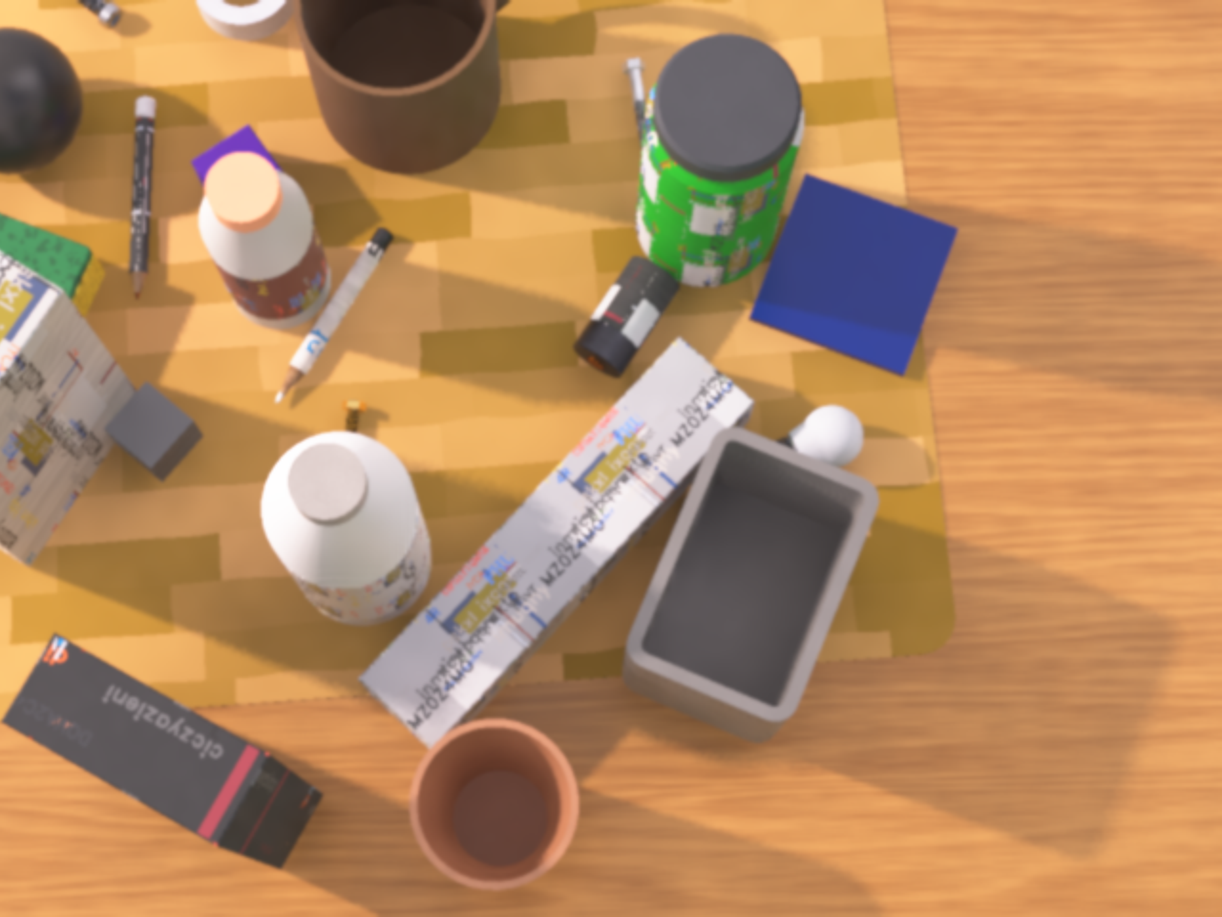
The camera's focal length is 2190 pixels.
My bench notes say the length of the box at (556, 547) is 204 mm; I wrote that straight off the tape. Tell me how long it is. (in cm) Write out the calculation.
Physical span = 20.4 cm (as stated)
Answer: 20.4 cm
